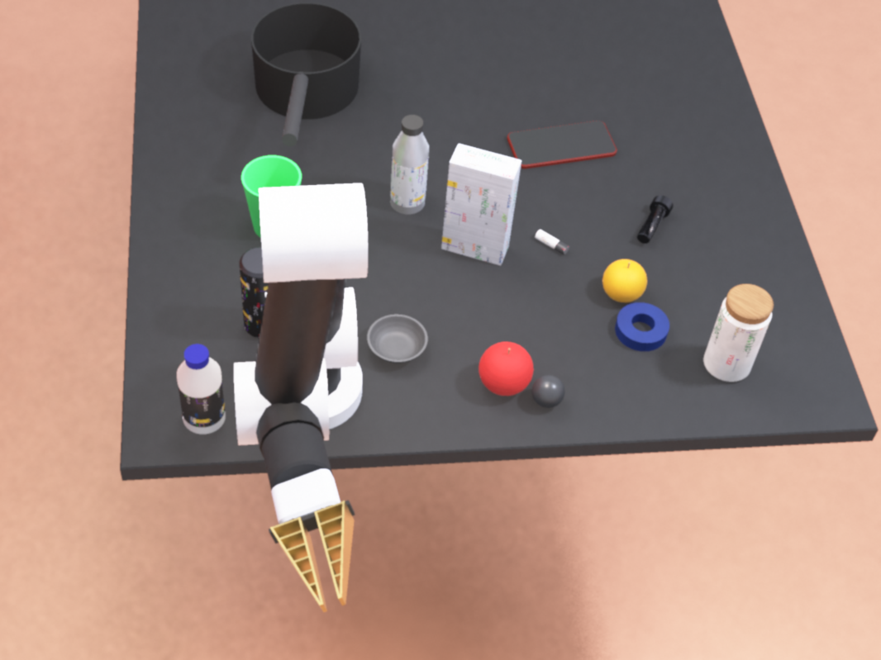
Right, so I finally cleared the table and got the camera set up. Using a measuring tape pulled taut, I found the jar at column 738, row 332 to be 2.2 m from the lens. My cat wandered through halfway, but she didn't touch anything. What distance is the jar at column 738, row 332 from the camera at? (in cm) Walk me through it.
Distance ~ 220.0 cm (from the question)
No estimate is needed, so the answer is 220.0 cm.
